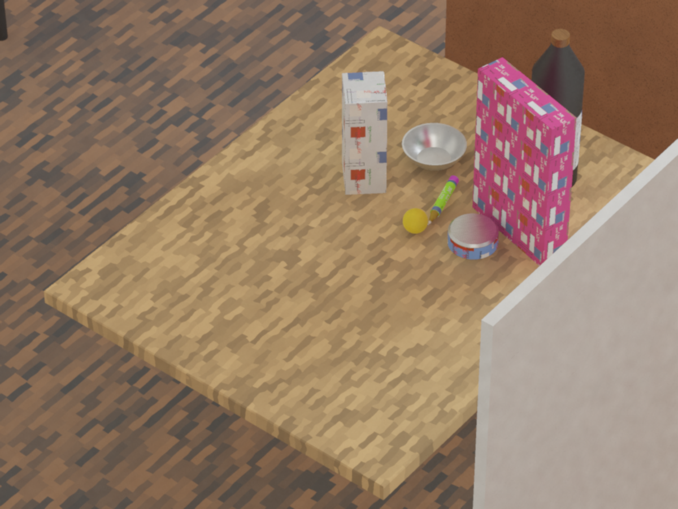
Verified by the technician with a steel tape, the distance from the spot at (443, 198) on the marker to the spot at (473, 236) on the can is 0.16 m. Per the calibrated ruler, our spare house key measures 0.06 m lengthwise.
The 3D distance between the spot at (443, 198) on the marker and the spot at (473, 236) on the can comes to 0.16 m.
